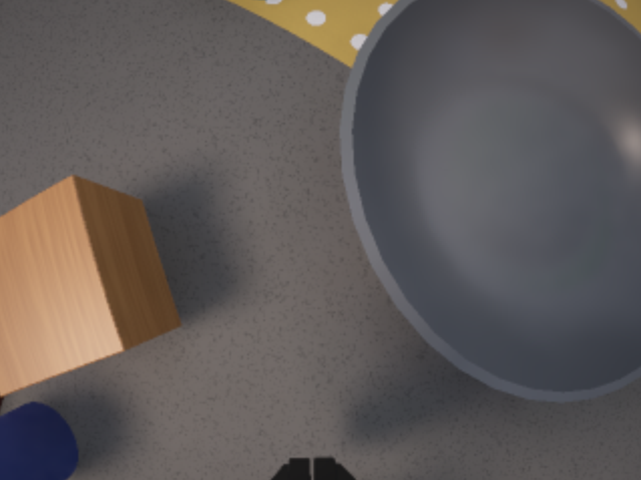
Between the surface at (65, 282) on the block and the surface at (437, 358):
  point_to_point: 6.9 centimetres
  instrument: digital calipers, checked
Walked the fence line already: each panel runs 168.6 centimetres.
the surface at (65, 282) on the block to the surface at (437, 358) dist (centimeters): 6.9
